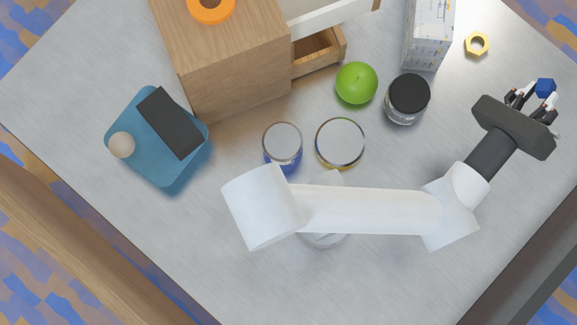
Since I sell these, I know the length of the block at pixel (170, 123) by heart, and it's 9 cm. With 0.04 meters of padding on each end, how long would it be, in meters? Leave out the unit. 0.17
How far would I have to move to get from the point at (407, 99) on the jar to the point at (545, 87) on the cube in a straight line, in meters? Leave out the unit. 0.26
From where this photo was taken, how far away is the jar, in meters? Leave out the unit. 1.58
